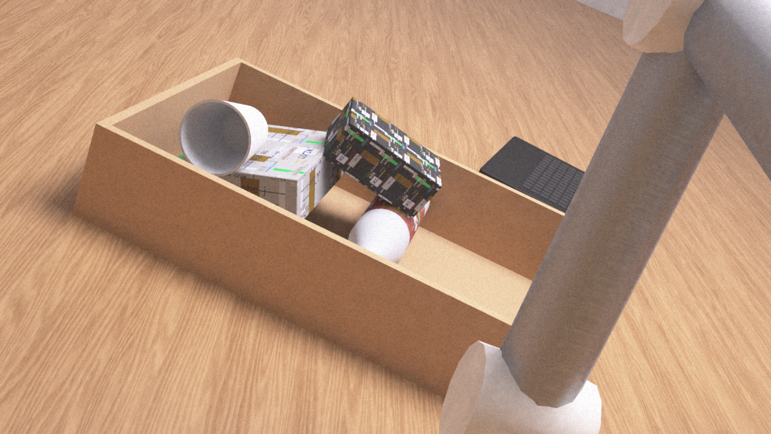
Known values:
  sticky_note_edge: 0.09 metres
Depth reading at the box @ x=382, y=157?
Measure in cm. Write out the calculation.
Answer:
True size ≈ 16.8 cm
Edges: (332, 122), (434, 195)
Size in pixels = √((434 − 332)² + (195 − 122)²) = 125 px
Focal length ≈ 850 px
Depth = focal length × true size ÷ size in pixels = 850 × 16.8 ÷ 125 = 114.2 cm
